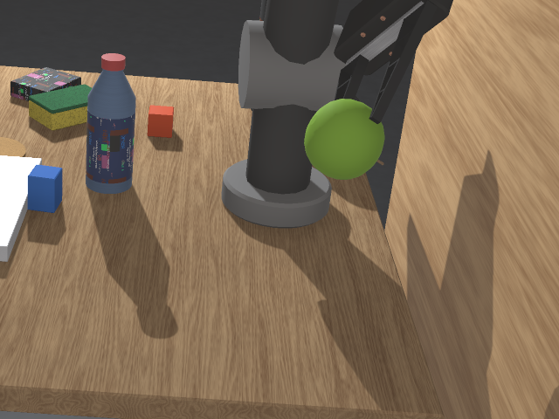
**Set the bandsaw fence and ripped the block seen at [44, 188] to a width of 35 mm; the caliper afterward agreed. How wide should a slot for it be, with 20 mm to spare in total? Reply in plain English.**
Going by the figure you gave, it's 55 mm.

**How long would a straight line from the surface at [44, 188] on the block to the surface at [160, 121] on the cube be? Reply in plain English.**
The Euclidean distance from the surface at [44, 188] on the block to the surface at [160, 121] on the cube measures 240 mm.

